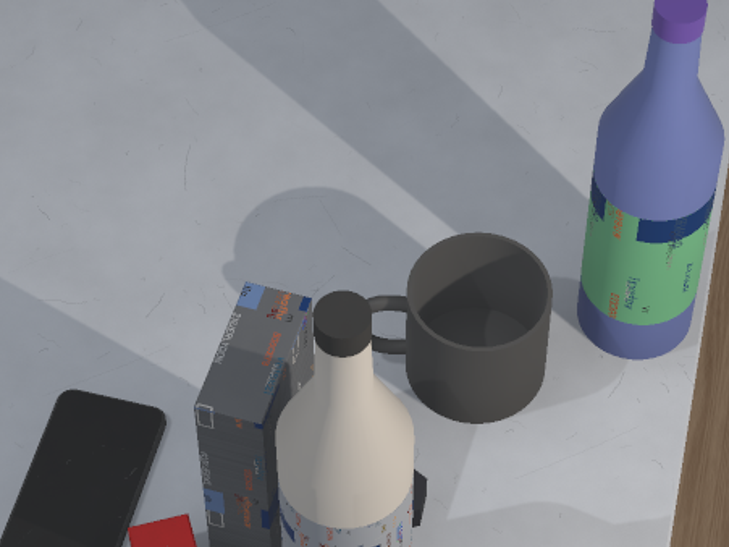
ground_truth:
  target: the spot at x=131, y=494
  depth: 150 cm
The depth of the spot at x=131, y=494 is 150 cm.
